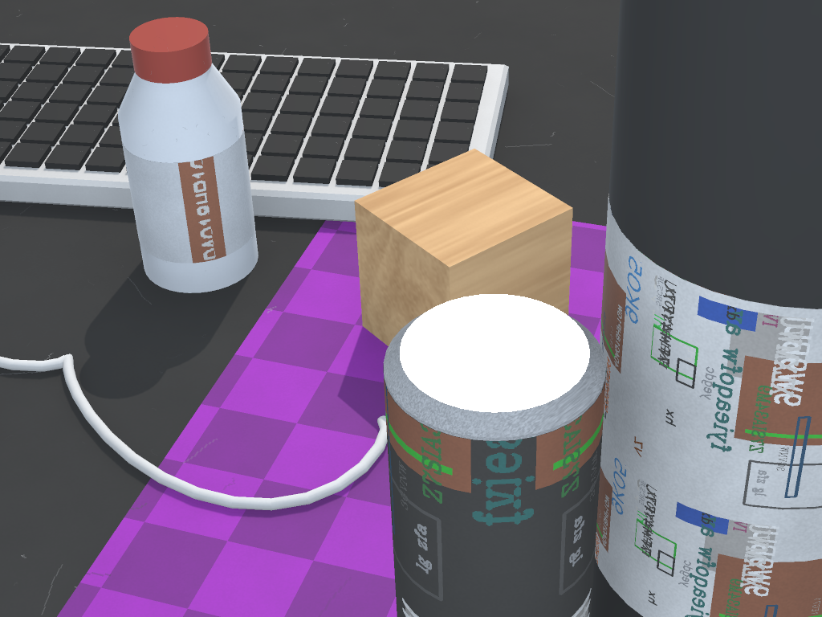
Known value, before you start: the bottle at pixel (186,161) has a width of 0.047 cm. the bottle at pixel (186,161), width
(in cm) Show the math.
0.047 cm can't be right, so I'll go by the picture.
Depth ≈ 57.2 cm
Edge pixels: (125, 162), (245, 147)
Apparent size = √((245 − 125)² + (162 − 147)²) = 121 px
Focal length ≈ 1450 px
Physical size = depth × apparent size ÷ focal length = 57.2 × 121 ÷ 1450 = 4.8 cm
